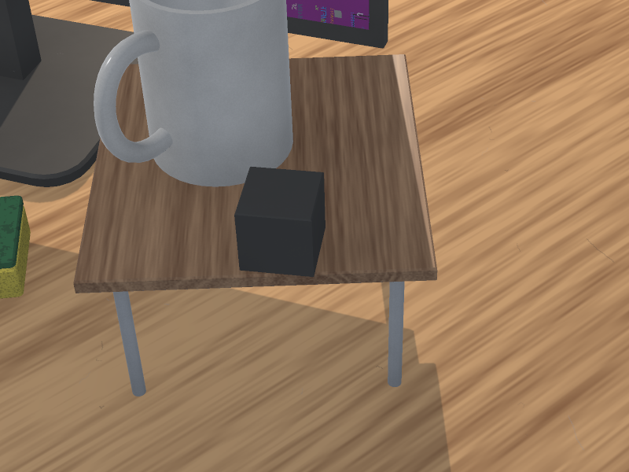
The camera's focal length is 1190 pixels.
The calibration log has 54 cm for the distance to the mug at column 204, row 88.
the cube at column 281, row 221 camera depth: 50.9 cm
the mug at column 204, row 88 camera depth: 54 cm
